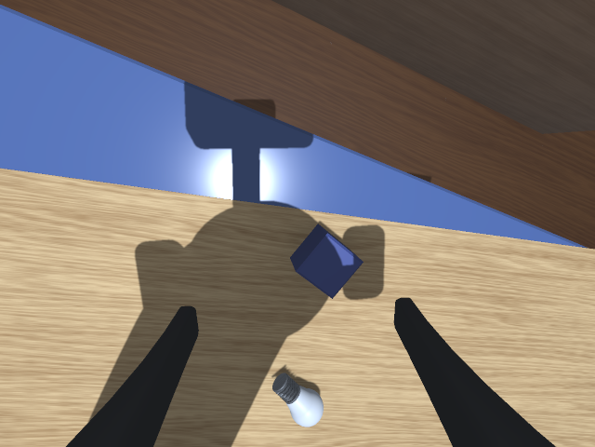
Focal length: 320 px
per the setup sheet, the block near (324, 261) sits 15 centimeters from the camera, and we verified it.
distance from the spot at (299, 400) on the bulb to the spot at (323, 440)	4.9 centimeters
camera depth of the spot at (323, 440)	19.9 centimeters
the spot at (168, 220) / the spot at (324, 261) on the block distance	7.8 centimeters
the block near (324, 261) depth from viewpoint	15 centimeters
